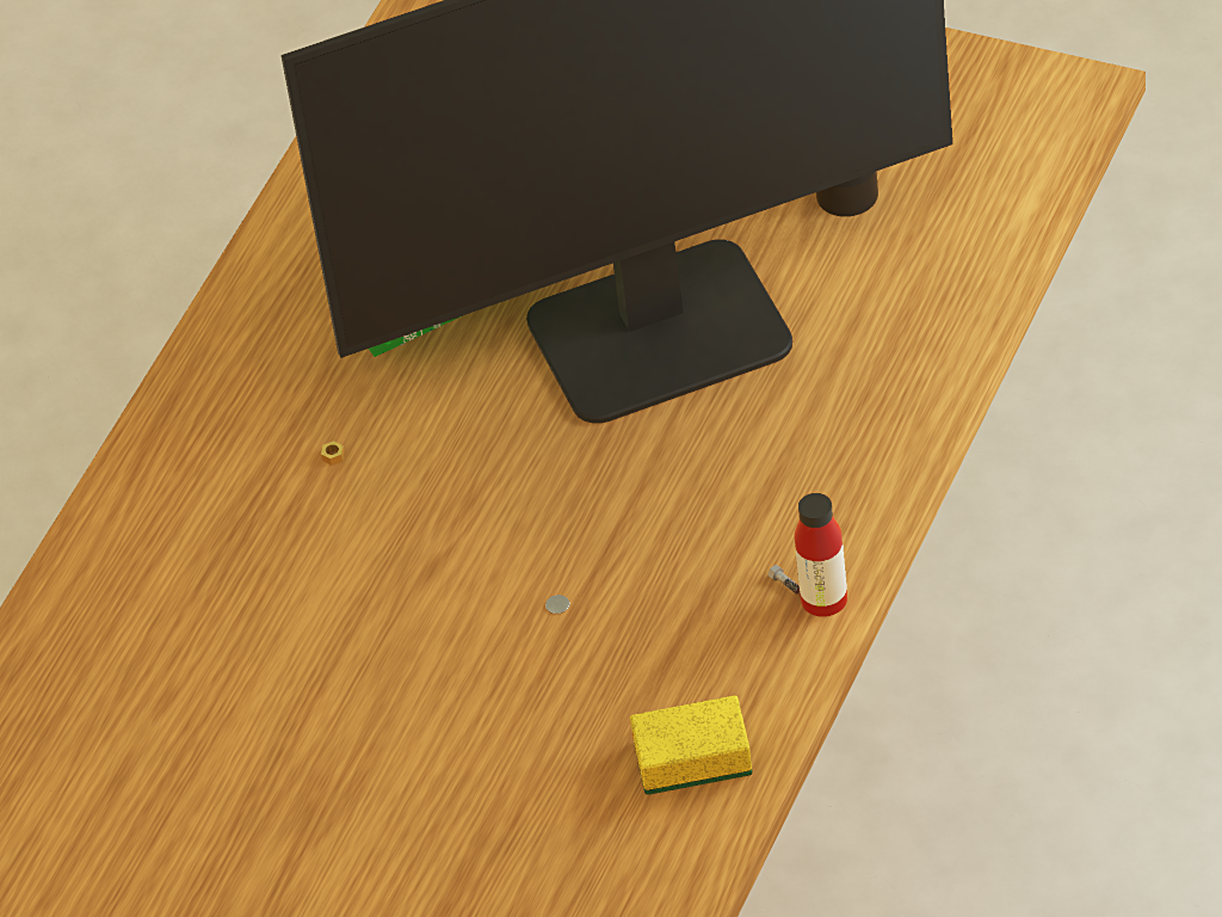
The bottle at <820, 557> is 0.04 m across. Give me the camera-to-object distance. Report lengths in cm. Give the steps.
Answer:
Physical size: about 4.0 cm (from the question)
Edge pixels: (796, 557), (842, 552)
Apparent size = sqrt((842 - 796)^2 + (557 - 552)^2) = 46 px
Focal length: about 5420 px
Depth = focal length * physical size / apparent size = 5420 * 4.0 / 46 = 471.3 cm
